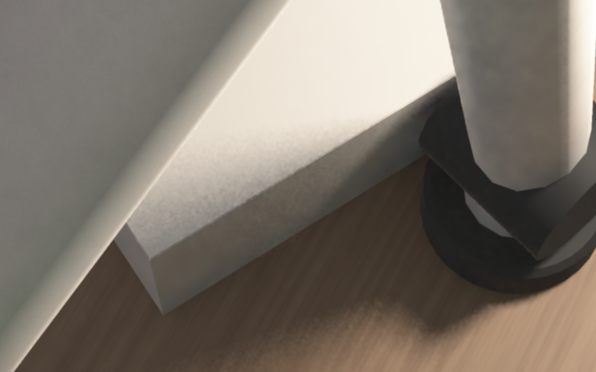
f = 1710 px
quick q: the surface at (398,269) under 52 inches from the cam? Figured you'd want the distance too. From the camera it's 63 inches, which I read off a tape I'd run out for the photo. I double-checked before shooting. No
